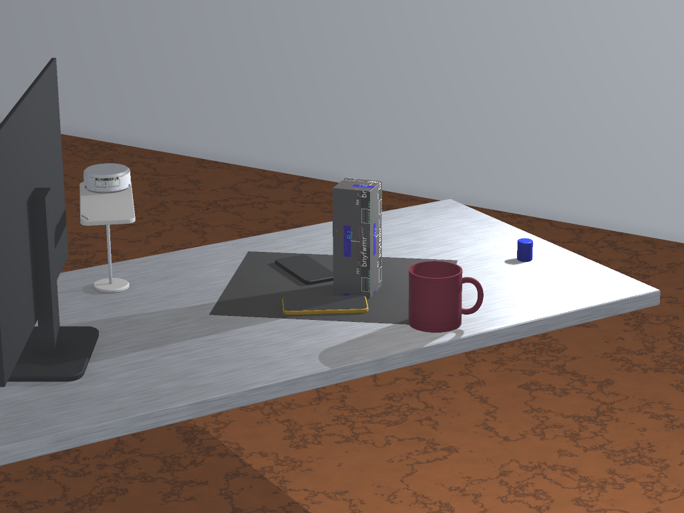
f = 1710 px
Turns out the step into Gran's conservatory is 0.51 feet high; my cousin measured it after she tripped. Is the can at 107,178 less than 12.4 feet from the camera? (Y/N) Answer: Y
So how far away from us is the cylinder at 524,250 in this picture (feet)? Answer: It's roughly 10.6 feet from the lens.
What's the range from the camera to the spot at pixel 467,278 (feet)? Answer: 9.5 feet.
